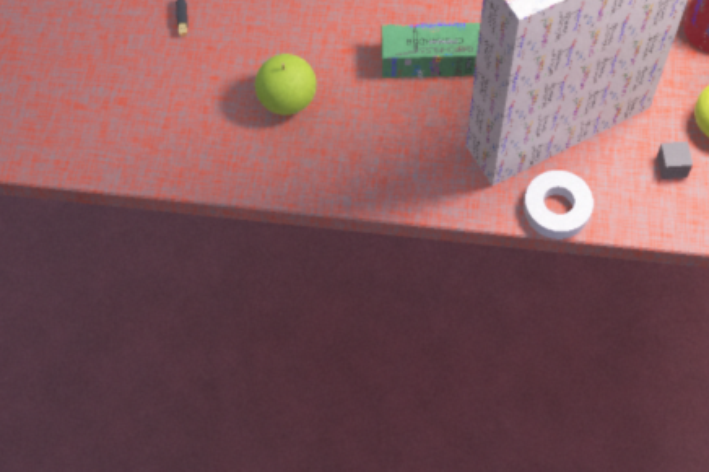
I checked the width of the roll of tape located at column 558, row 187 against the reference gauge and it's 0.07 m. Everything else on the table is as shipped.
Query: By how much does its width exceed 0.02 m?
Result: 0.05 m.
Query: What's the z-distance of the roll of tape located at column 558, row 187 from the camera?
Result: About 1.38 m.
